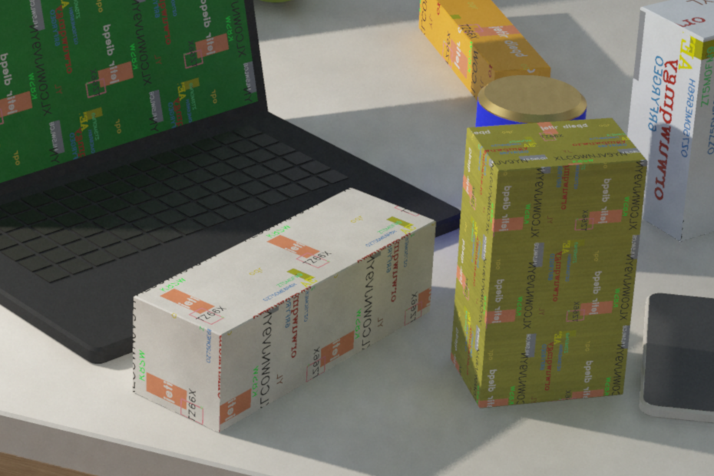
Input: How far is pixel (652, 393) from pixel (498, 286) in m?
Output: 0.13
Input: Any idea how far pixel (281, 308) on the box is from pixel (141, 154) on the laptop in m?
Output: 0.34
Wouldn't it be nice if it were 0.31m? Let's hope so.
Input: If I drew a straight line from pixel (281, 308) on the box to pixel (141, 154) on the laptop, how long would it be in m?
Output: 0.34
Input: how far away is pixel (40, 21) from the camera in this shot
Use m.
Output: 1.86
